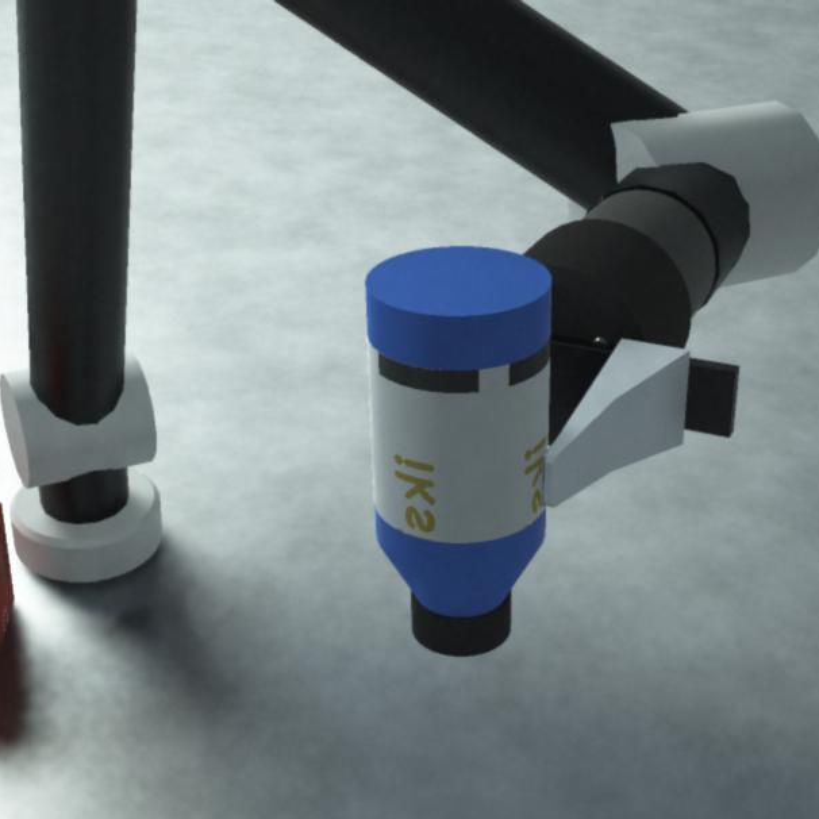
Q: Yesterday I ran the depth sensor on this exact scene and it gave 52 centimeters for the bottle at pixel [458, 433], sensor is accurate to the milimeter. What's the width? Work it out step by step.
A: Depth ≈ 52.0 cm (given)
Edges: (372, 451), (545, 451)
Size in the image = 545 - 372 = 173 px
Focal length ≈ 1410 px
Physical size = depth · size in the image / focal length = 52.0 · 173 / 1410 = 6.4 cm
